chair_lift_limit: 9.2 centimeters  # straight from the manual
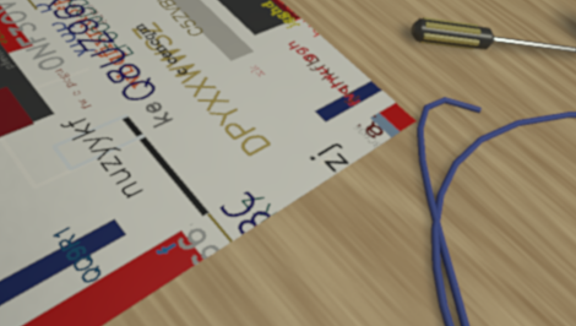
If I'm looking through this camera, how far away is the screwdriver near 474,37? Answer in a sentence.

I'd say 26.7 centimeters.

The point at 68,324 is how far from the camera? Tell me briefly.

Roughly 17.1 centimeters.

